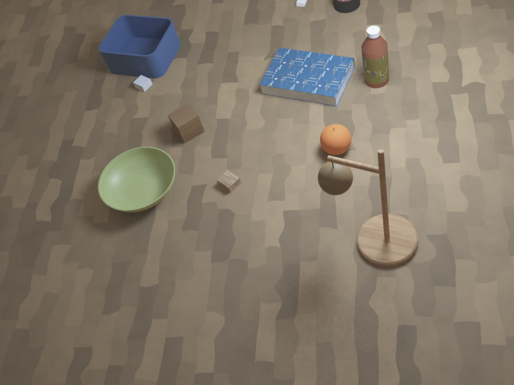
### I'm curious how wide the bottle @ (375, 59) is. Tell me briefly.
Roughly 6 cm.

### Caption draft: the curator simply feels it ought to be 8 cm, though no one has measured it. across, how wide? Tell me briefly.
The bottle @ (375, 59): about 6 cm.

